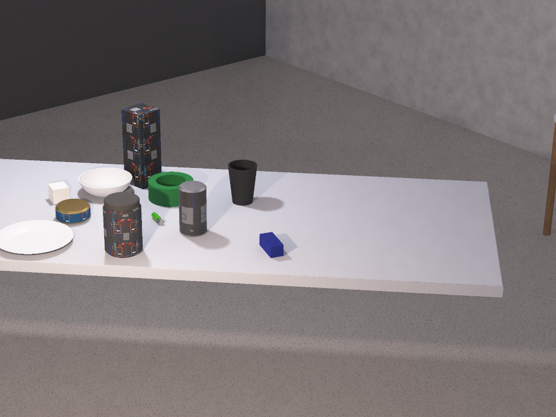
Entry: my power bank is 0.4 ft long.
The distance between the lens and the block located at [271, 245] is 9.4 ft.
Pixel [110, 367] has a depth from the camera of 12 ft.
